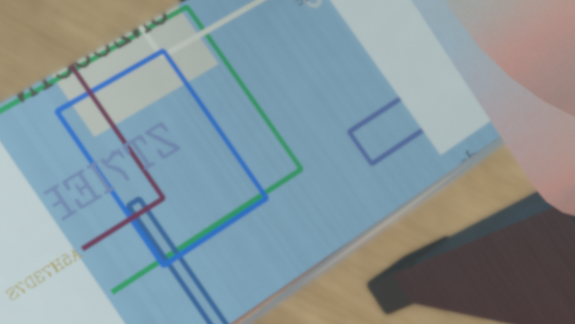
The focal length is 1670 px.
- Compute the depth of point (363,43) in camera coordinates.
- That's 359 millimetres.
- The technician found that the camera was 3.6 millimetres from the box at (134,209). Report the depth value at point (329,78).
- Its depth is about 354 millimetres.
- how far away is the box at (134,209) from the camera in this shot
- About 329 millimetres, going by the photo. Is 3.6 millimetres a typo?
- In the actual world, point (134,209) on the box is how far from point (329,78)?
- That's roughly 53 millimetres.
